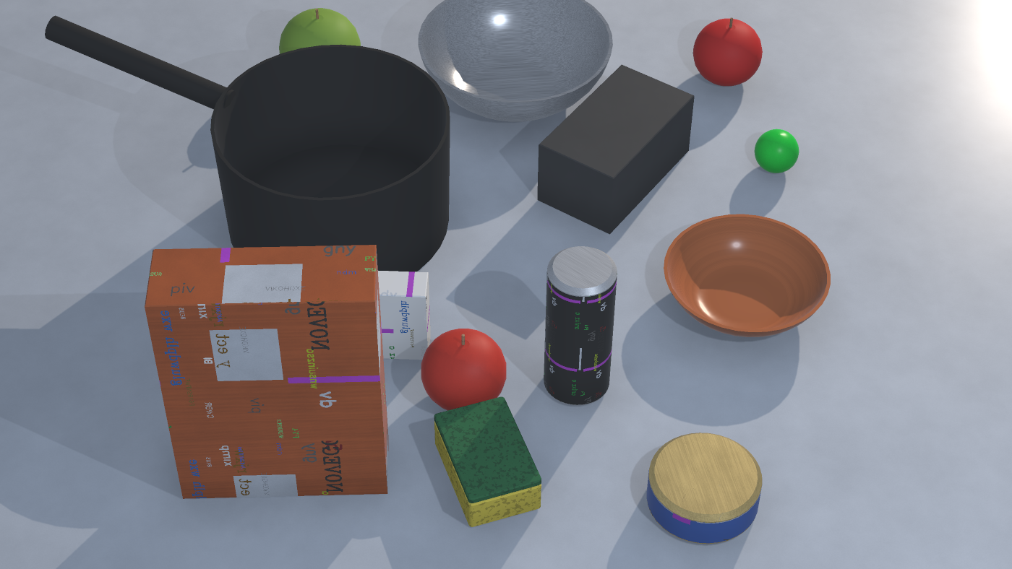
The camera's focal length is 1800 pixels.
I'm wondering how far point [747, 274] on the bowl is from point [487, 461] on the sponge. 0.32 metres
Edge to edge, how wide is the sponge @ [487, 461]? 0.06 metres
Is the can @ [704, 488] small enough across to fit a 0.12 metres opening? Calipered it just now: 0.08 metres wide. yes
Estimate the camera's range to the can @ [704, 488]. 1.29 metres
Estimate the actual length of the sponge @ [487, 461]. 0.09 metres
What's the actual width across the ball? 0.04 metres
